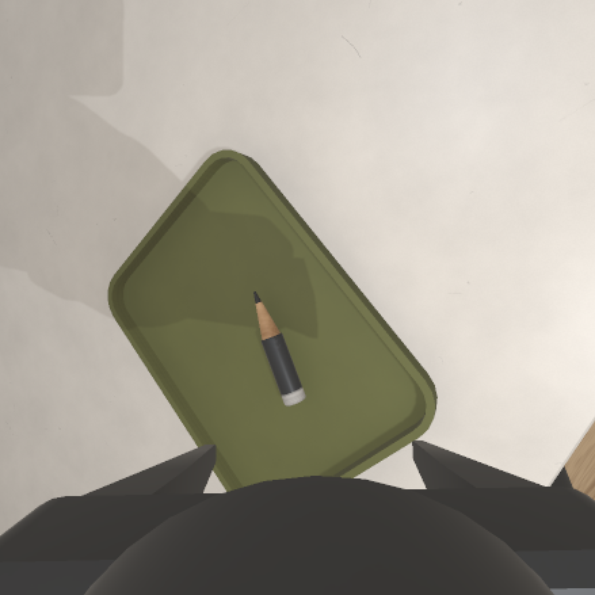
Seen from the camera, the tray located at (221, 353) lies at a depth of 31.3 centimeters.
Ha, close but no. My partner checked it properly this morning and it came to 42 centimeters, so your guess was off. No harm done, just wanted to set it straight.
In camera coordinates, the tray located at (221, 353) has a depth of 42 centimeters.
